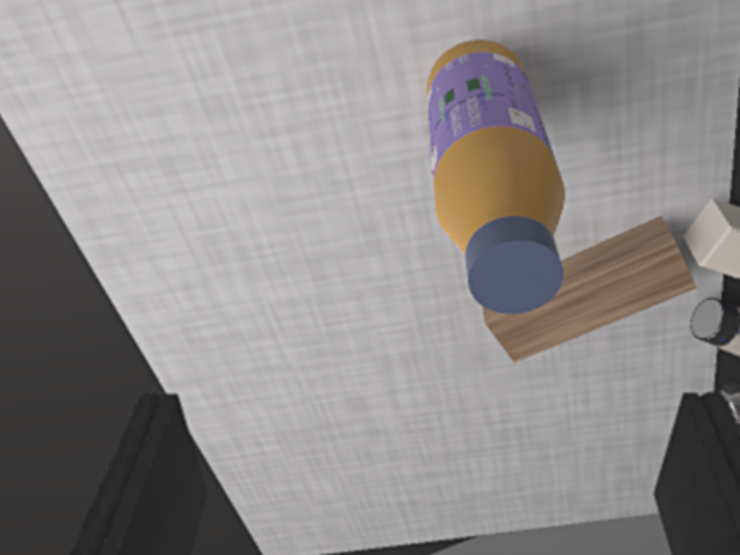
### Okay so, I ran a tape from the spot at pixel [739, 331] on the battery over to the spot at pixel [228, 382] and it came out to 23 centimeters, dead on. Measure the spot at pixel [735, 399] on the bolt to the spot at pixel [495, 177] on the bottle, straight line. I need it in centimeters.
Approx. 22.9 centimeters

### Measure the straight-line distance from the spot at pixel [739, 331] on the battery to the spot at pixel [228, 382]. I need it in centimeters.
23 centimeters

